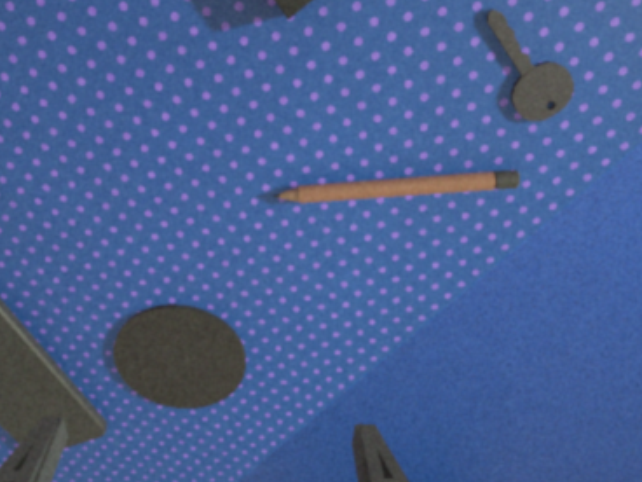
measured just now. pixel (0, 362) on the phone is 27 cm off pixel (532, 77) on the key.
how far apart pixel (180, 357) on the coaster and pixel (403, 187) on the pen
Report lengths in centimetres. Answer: Measured in 3D, the distance from pixel (180, 357) on the coaster to pixel (403, 187) on the pen is 14 cm.
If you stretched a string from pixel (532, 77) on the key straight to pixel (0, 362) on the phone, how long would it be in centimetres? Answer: In the real scene, pixel (532, 77) on the key and pixel (0, 362) on the phone are separated by 27 cm, point to point.
